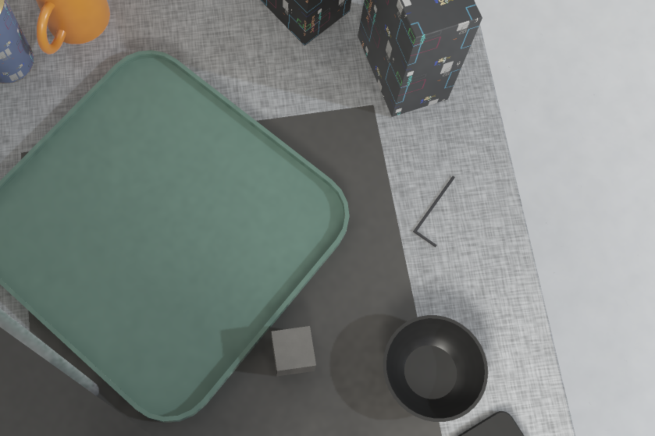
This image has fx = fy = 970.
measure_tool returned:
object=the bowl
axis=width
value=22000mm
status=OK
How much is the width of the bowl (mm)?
That 22000mm doesn't fit this picture. I'd estimate 93mm.
